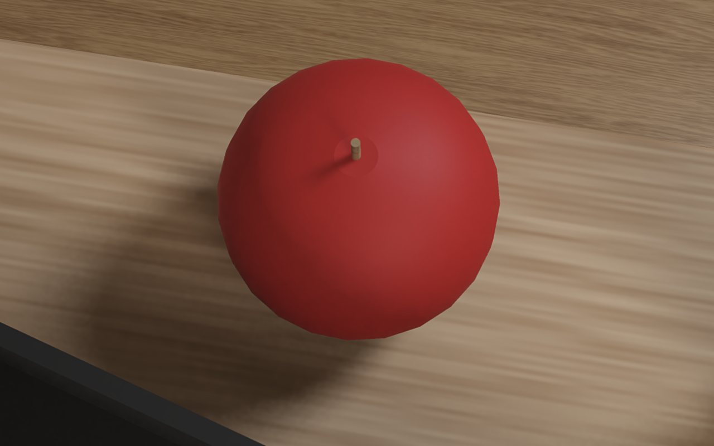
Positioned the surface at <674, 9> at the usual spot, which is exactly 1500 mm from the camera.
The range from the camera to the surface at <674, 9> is 1500 mm.
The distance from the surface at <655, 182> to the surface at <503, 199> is 66 mm.
